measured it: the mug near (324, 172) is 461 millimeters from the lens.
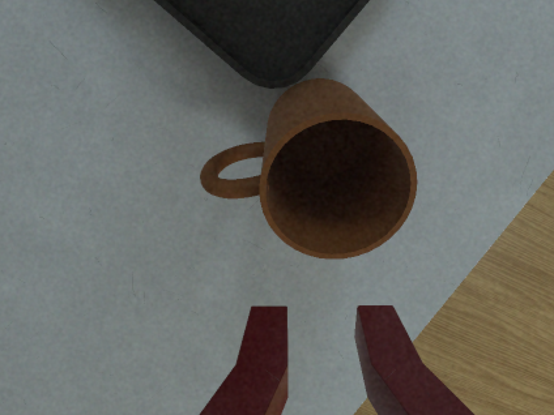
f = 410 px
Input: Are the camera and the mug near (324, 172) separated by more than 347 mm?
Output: Yes.
